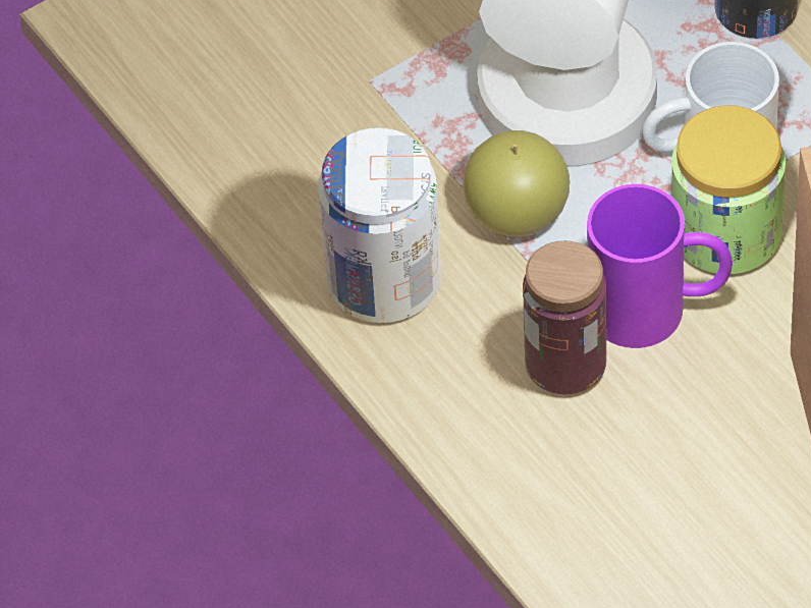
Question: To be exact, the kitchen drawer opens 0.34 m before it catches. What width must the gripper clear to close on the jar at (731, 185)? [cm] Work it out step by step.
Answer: Depth ≈ 358.9 cm
Edge pixels: (672, 186), (784, 191)
Size in pixels = sqrt((784 - 672)^2 + (191 - 186)^2) = 112 px
Focal length ≈ 4760 px
True size = depth * size in pixels / focal length = 358.9 * 112 / 4760 = 8.4 cm
